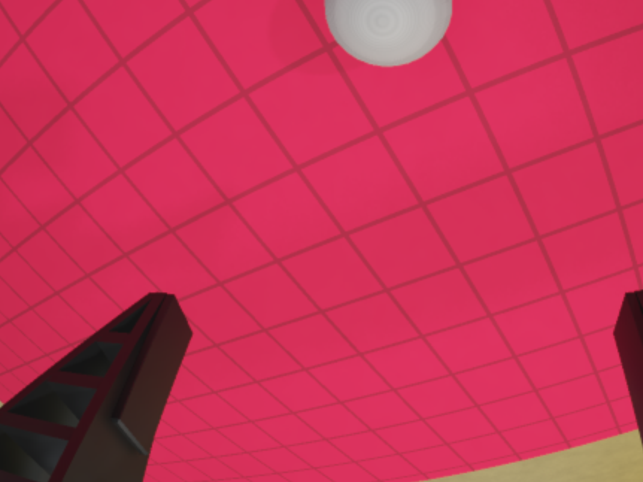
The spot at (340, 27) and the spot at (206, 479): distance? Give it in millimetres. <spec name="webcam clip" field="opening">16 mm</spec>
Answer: 480 mm.
